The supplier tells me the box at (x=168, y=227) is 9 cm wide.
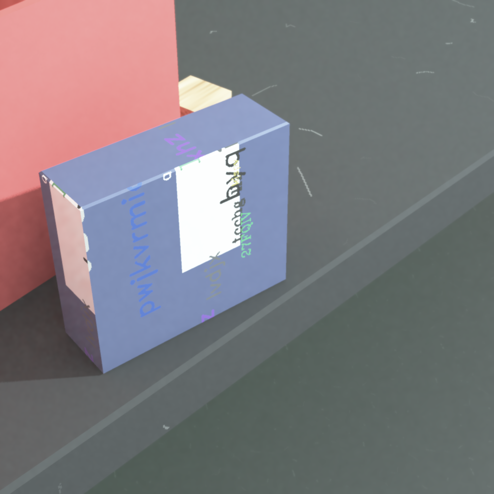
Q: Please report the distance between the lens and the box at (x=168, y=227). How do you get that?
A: True size ≈ 9.0 cm (from the question)
Edge pixels: (56, 278), (287, 189)
Apparent size = sqrt((287 - 56)^2 + (278 - 189)^2) = 248 px
Focal length ≈ 940 px
Distance from the camera = focal length * true size / apparent size = 940 * 9.0 / 248 = 34.1 cm
